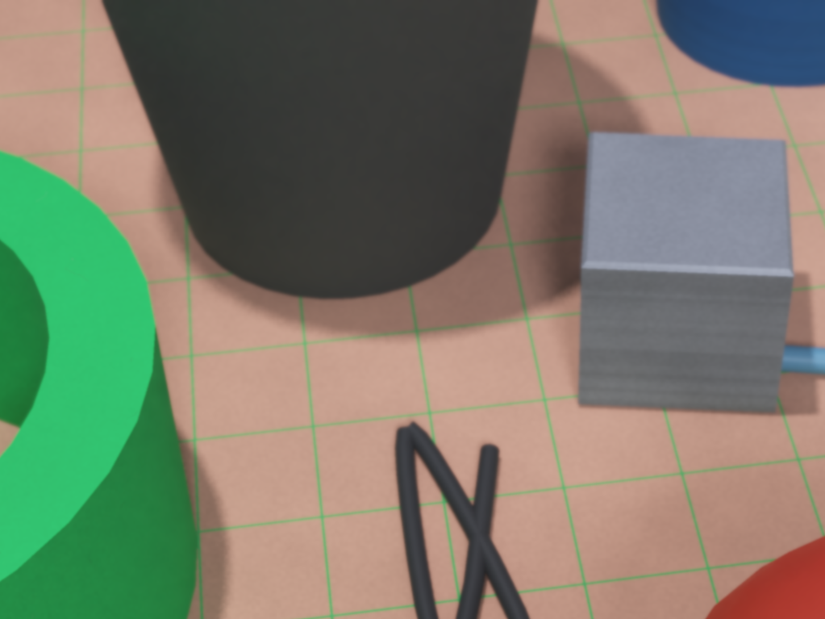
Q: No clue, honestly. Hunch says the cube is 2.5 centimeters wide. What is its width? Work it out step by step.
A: Depth ≈ 29.6 cm
Opposite edges: (581, 268), (794, 276)
Apparent size = √((794 − 581)² + (276 − 268)²) = 213 px
Focal length ≈ 1890 px
Actual size = depth × apparent size / focal length = 29.6 × 213 / 1890 = 3.3 cm
